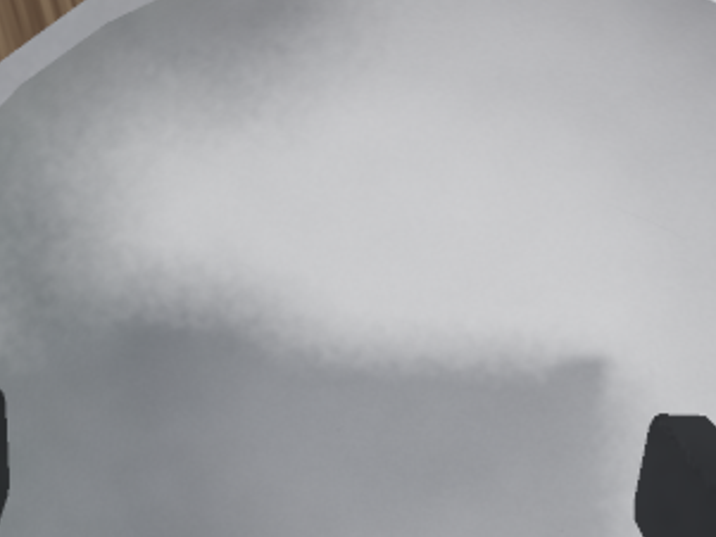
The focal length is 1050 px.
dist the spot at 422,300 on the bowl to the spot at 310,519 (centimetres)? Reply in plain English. Roughly 4.1 centimetres.
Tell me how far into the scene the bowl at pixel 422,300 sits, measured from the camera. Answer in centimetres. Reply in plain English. Estimated at 15.4 centimetres.
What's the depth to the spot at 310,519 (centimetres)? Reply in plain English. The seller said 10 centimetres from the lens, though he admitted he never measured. Estimated at 16.8 centimetres.
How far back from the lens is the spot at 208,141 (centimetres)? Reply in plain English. Close to 13.8 centimetres.
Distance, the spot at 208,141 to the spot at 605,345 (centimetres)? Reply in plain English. About 6.5 centimetres.
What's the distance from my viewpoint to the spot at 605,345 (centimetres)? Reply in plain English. It's 15.8 centimetres away.
